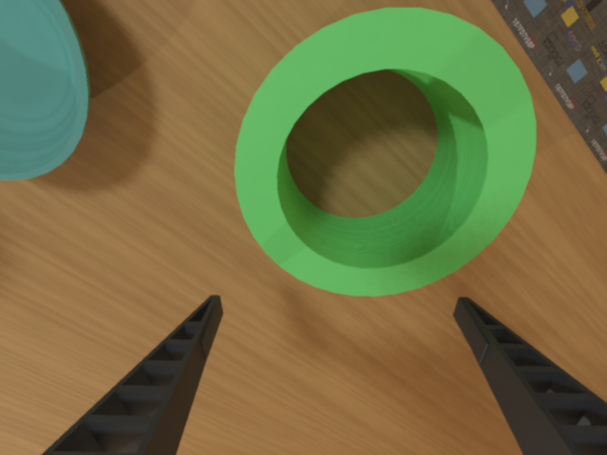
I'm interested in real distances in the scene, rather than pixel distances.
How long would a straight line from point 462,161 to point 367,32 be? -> 6.7 cm
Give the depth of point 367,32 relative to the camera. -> 8.8 cm
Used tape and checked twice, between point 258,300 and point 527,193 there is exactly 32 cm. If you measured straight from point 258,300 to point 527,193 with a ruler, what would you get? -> 32 cm
